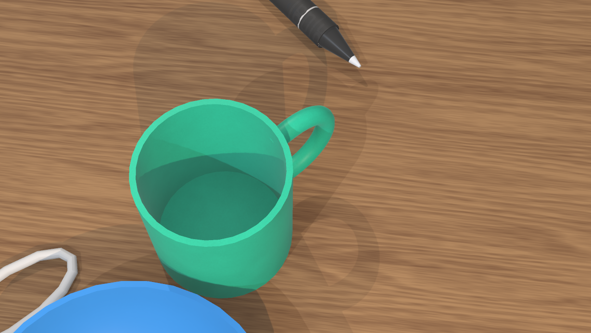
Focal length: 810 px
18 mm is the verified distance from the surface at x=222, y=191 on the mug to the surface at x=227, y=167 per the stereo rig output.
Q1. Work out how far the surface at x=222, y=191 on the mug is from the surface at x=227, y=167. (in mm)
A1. 18 mm

